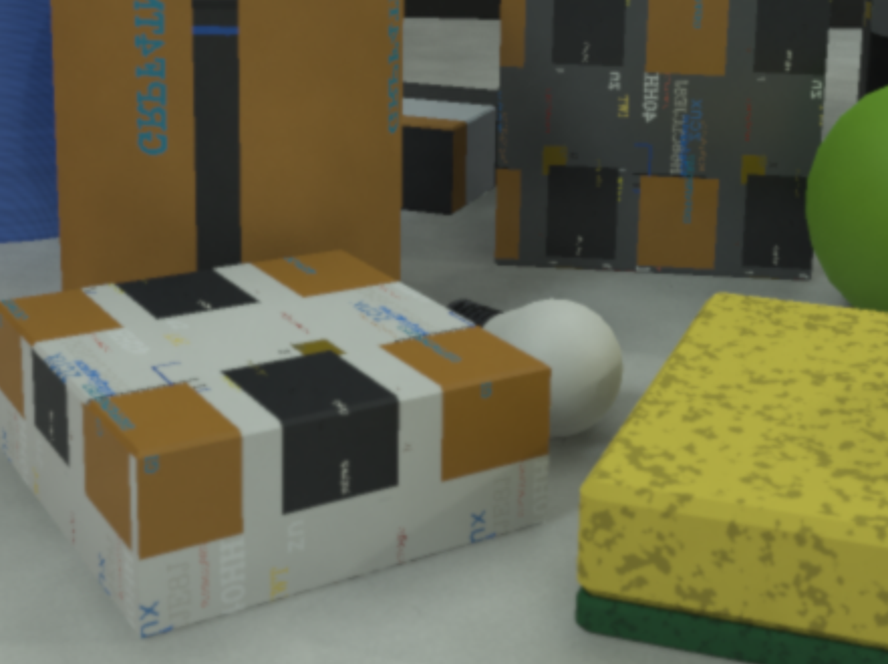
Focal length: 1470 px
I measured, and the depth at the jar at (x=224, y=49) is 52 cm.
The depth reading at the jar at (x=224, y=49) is 52 cm.
